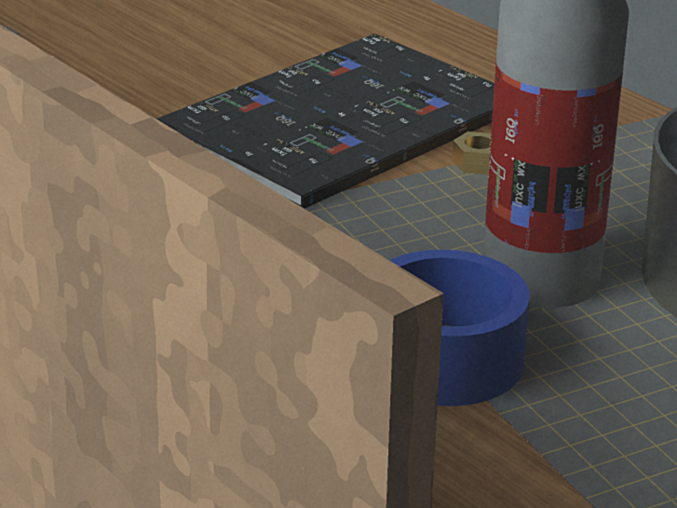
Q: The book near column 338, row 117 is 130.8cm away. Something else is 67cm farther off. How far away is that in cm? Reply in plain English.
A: It works out to 197.8cm.
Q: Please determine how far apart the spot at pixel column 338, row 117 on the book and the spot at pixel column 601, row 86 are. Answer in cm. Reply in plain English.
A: It comes to 31.4cm.
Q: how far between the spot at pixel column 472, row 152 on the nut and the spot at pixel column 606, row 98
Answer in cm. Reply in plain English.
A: 21.8cm
